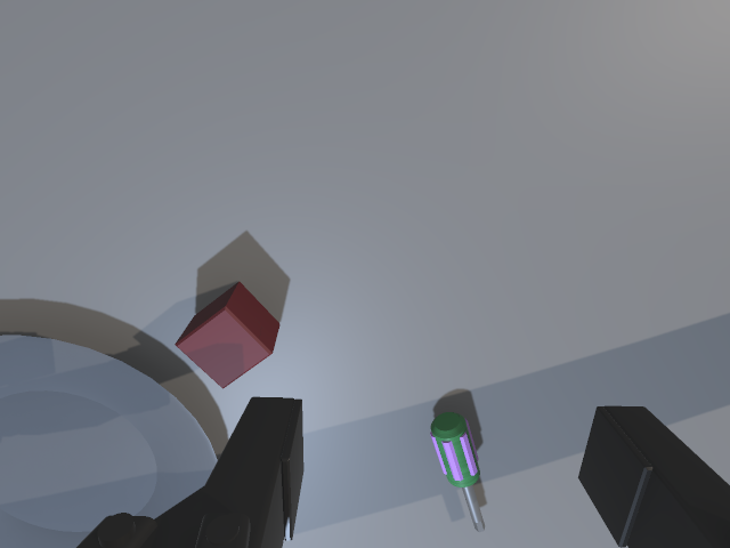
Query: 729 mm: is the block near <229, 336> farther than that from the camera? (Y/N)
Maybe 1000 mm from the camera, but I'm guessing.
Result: N
